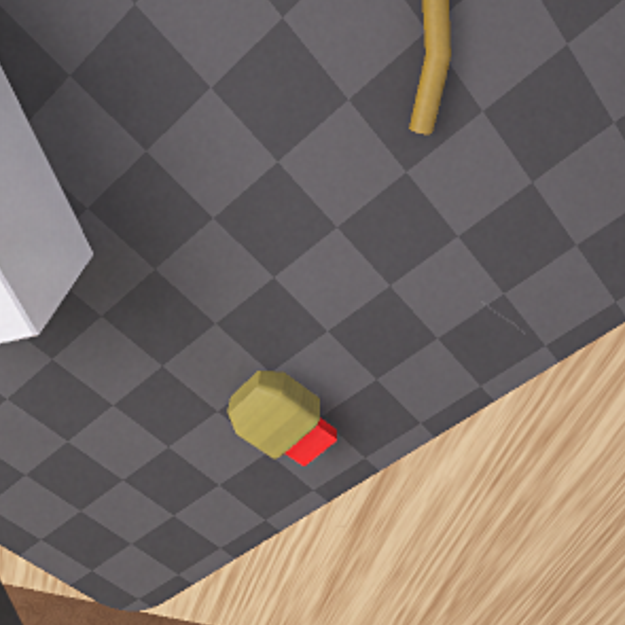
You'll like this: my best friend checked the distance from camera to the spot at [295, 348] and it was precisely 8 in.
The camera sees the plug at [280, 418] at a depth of 8 in.
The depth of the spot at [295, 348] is 8 in.
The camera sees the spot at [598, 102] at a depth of 6 in.
